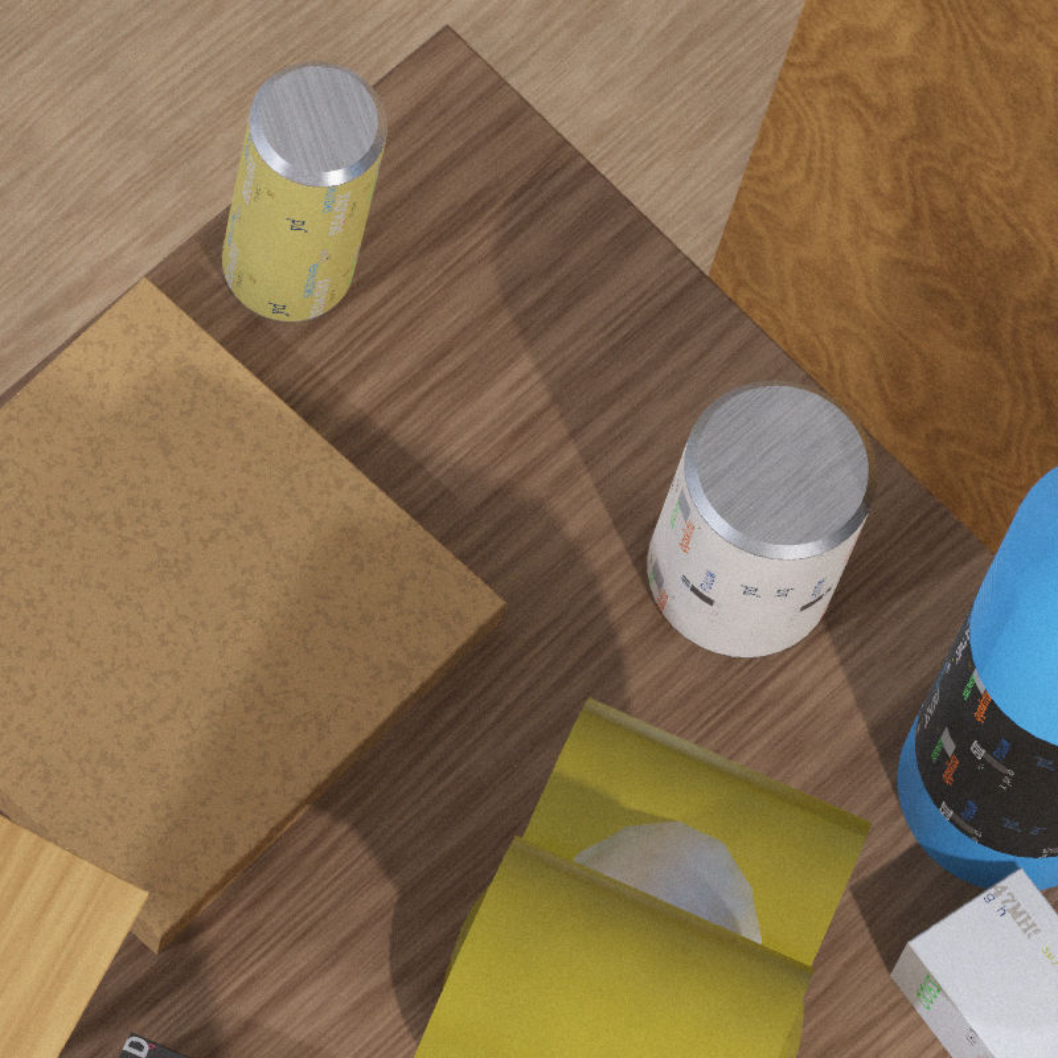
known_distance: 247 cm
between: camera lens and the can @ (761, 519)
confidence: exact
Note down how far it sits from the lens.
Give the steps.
Depth = 247.0 cm (given)
There's nothing to calculate: the depth is 247.0 cm.
